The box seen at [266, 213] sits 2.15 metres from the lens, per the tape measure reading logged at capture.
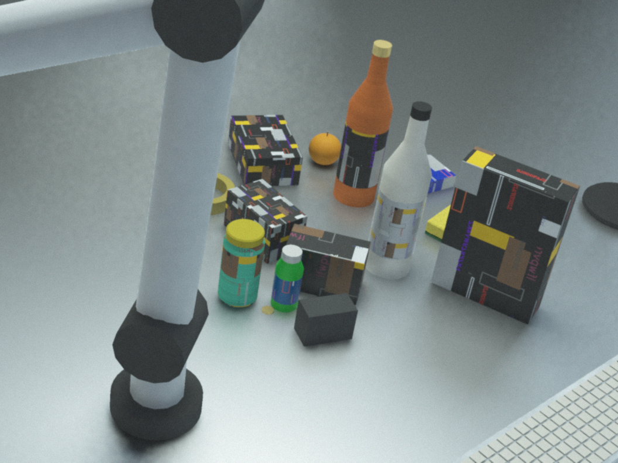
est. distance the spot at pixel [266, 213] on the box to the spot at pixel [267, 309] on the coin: 0.21 metres
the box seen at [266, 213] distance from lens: 2.15 metres
